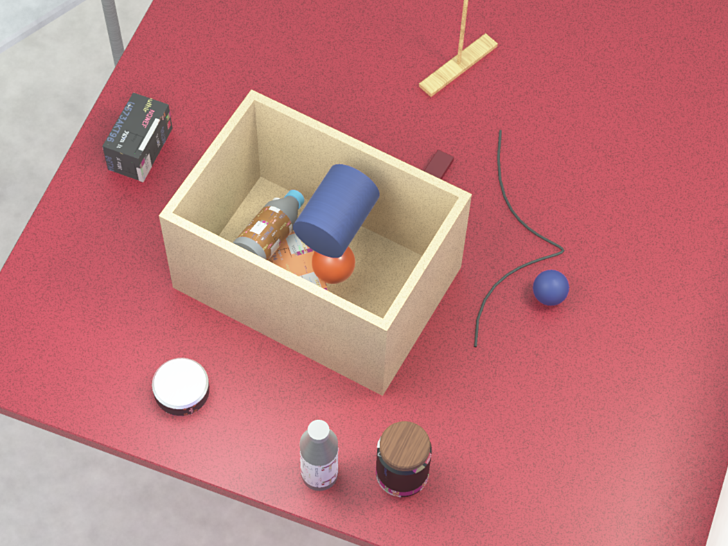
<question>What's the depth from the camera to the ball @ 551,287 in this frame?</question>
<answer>Estimated at 2.38 m.</answer>
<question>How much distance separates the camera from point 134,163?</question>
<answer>Somewhere near 2.48 m.</answer>
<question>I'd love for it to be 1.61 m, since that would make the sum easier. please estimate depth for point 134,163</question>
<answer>Roughly 2.48 m from the viewpoint.</answer>
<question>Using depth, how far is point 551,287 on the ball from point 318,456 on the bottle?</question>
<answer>Just about 0.48 m.</answer>
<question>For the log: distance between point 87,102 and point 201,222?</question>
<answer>Somewhere around 1.32 m.</answer>
